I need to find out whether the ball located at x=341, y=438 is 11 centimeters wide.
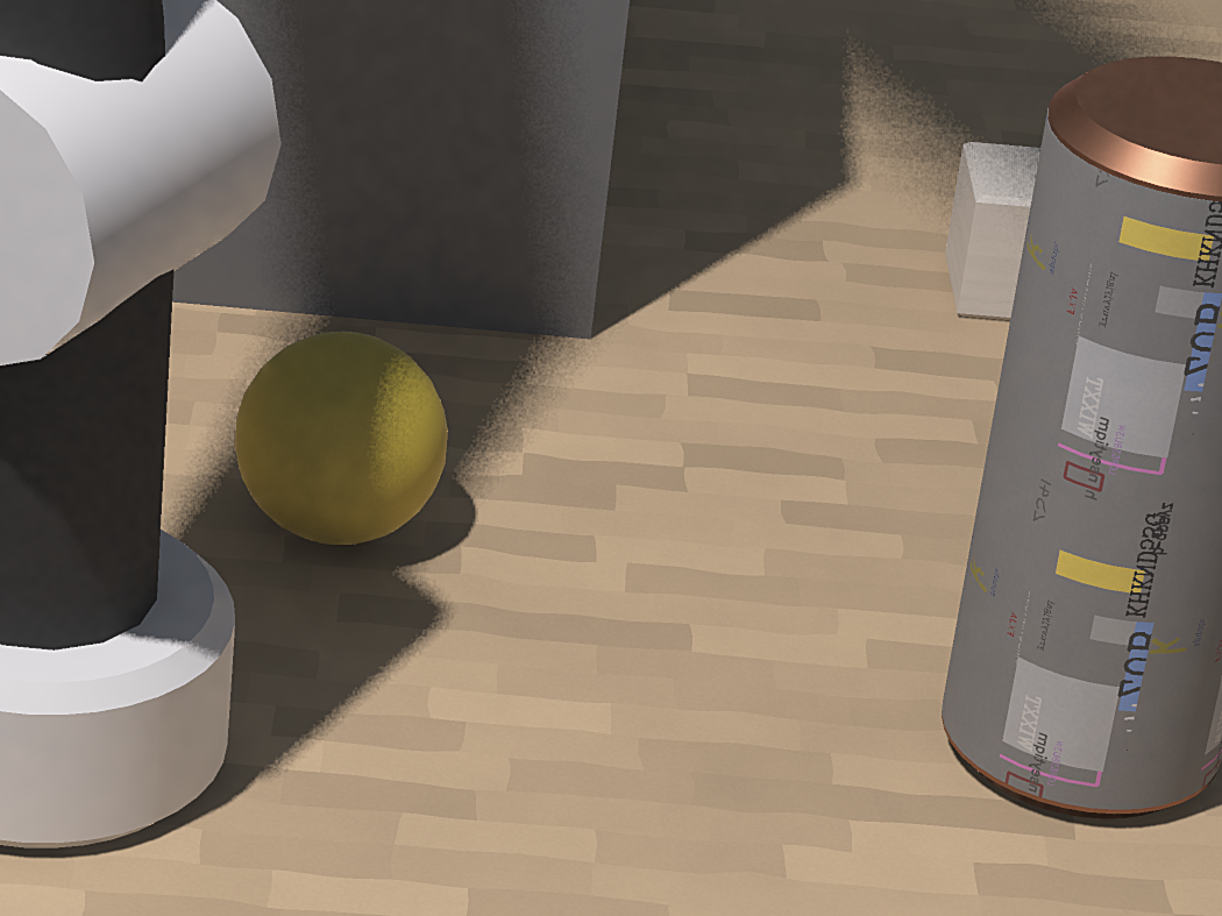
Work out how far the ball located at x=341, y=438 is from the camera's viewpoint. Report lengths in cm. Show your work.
Physical span ≈ 4.2 cm
Opposite edges: (235, 438), (446, 438)
Apparent span = 446 − 235 = 211 px
Focal length ≈ 3740 px
Depth = focal length × physical span ÷ apparent span = 3740 × 4.2 ÷ 211 = 74.4 cm
